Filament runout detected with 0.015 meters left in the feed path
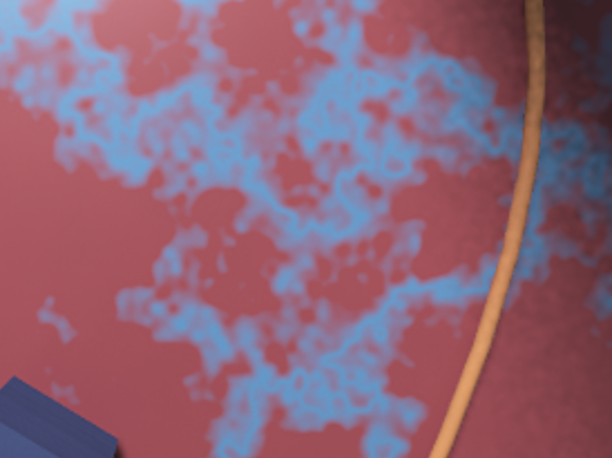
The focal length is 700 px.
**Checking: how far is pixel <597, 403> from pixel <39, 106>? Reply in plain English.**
I get 0.173 meters.

